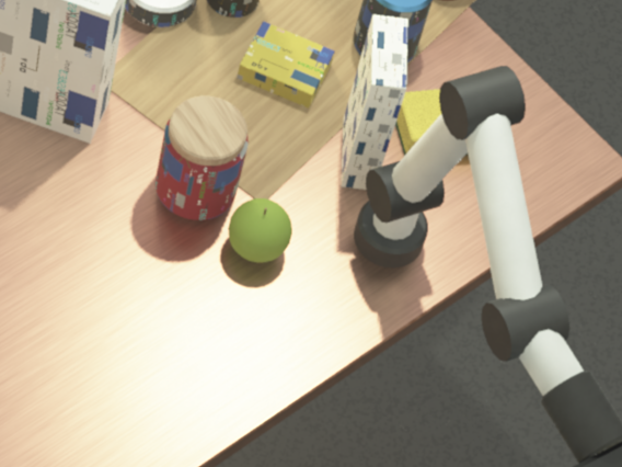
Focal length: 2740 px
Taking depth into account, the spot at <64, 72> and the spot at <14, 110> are 0.1 metres apart.
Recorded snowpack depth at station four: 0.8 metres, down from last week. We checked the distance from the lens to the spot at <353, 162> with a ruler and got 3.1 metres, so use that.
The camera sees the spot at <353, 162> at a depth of 3.1 metres.
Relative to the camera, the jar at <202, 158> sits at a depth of 3 metres.
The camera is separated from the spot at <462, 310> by 3.9 metres.
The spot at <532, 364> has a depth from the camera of 2.7 metres.
